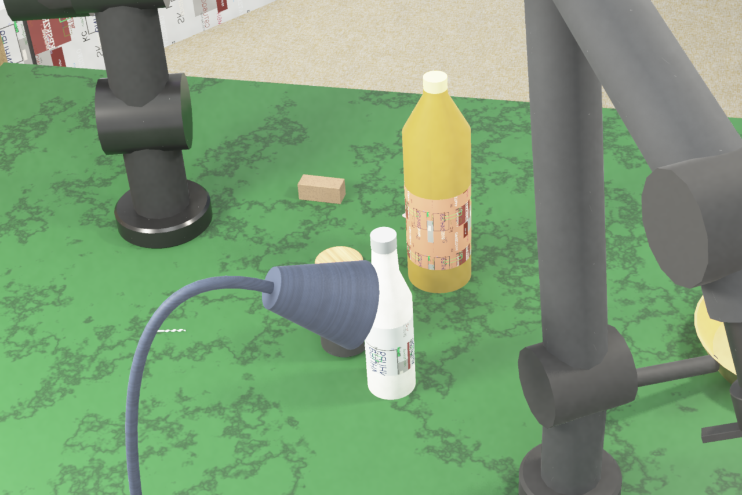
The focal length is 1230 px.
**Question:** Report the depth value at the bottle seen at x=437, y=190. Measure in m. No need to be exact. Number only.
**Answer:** 1.6

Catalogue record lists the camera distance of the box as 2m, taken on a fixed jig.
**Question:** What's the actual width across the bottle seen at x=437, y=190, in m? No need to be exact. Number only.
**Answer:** 0.1

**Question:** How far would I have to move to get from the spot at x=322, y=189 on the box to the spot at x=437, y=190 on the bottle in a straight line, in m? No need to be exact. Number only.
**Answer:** 0.3

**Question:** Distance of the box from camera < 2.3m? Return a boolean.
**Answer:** true

